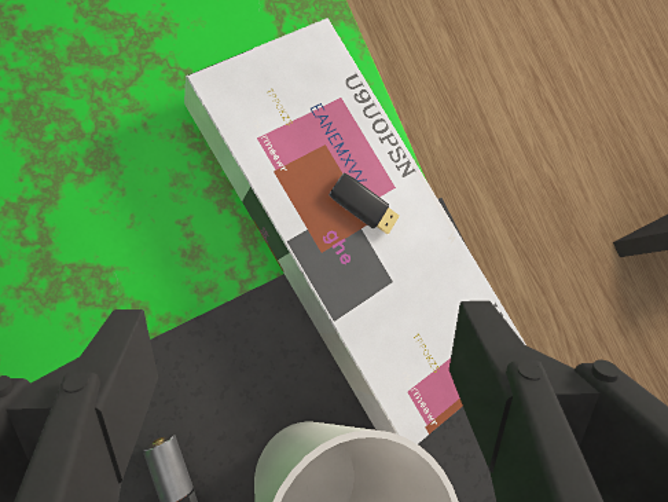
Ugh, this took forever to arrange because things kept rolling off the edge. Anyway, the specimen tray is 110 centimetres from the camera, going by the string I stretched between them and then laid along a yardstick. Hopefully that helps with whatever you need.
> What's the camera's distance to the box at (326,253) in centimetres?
28.3
